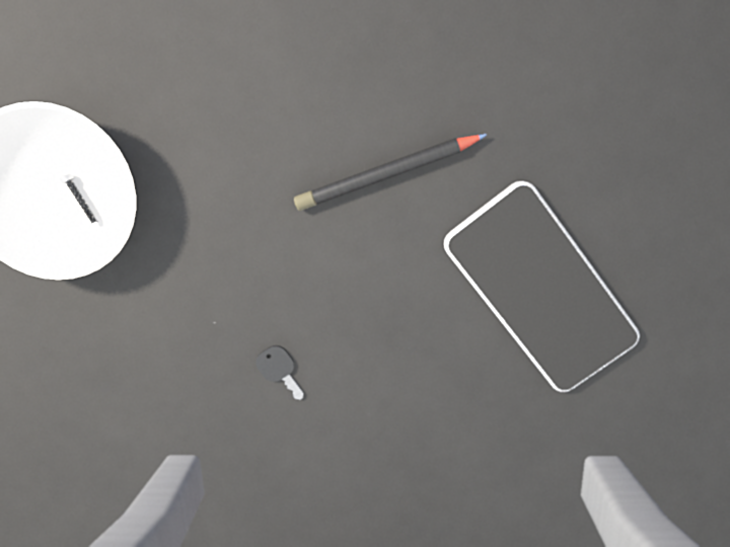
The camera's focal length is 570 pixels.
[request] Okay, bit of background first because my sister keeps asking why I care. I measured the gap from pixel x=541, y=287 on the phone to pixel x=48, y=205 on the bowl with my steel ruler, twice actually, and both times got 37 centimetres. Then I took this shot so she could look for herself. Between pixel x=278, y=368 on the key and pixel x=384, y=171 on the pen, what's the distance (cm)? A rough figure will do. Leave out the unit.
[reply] 18
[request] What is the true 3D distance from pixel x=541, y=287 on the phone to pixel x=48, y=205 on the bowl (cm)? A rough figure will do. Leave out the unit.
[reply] 37
